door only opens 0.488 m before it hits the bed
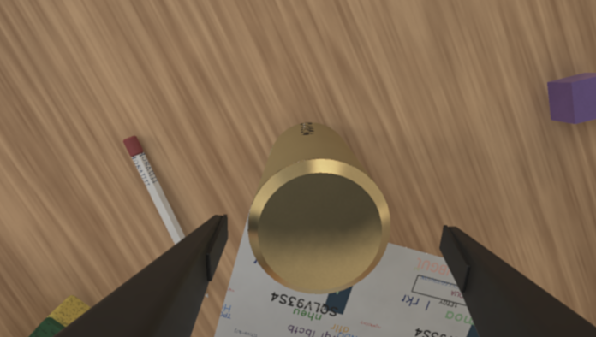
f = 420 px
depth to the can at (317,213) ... 0.15 m.
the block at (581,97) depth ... 0.249 m.
